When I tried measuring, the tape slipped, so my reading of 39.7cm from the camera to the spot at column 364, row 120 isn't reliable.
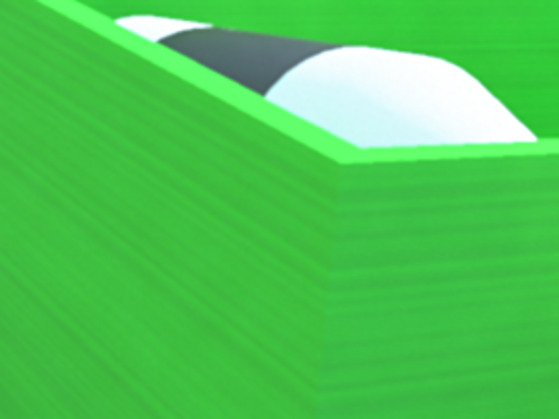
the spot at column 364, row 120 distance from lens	35cm
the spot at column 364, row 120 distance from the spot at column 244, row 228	13cm
